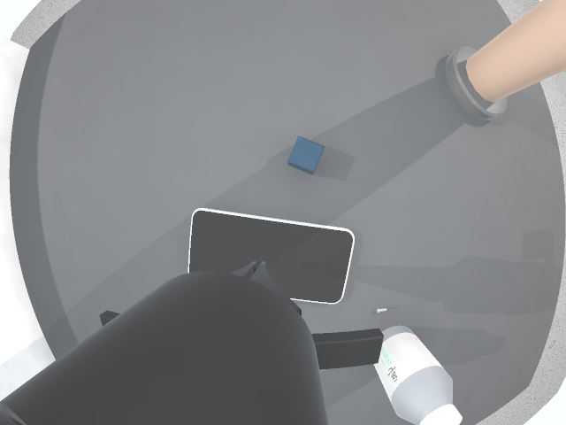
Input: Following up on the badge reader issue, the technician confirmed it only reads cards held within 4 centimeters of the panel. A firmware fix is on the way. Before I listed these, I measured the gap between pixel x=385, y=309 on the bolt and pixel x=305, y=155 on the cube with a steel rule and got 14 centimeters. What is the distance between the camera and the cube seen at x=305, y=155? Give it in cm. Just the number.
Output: 15
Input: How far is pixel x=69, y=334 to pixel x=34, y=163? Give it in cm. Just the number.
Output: 25
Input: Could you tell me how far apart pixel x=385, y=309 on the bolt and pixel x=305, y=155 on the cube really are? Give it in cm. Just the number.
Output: 14
